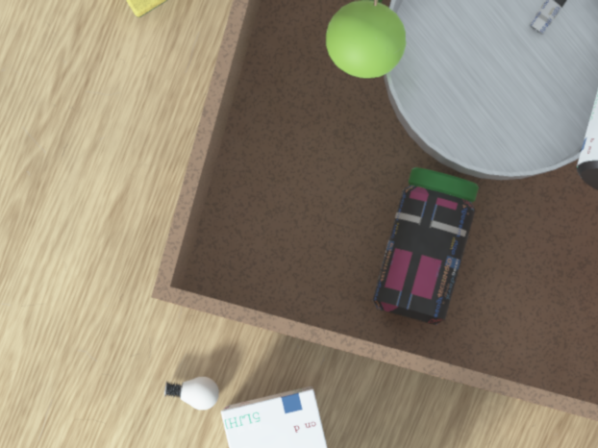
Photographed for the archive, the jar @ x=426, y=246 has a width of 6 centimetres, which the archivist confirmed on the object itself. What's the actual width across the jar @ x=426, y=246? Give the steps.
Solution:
Physical size ≈ 6.0 cm, as given
So the width is 6.0 cm.
